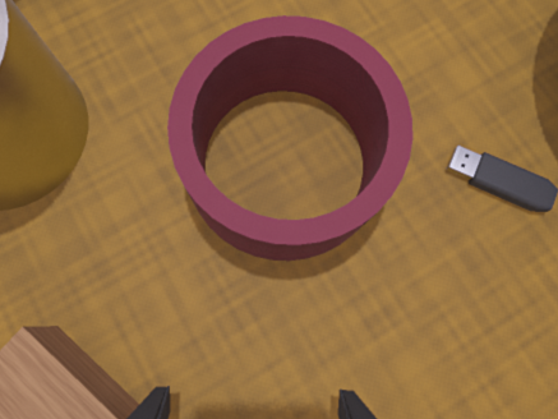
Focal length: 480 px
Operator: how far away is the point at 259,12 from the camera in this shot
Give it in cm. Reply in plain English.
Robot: The point at 259,12 sits 24.9 cm from the camera.
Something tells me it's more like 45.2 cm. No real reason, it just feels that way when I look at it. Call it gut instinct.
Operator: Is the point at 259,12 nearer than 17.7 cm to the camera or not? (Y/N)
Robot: N.
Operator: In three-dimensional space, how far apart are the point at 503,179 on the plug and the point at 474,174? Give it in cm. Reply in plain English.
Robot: In the real scene, the point at 503,179 on the plug and the point at 474,174 are separated by 1.3 cm, point to point.
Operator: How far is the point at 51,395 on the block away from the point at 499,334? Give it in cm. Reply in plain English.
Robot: Straight-line distance, the point at 51,395 on the block to the point at 499,334: 18.7 cm.
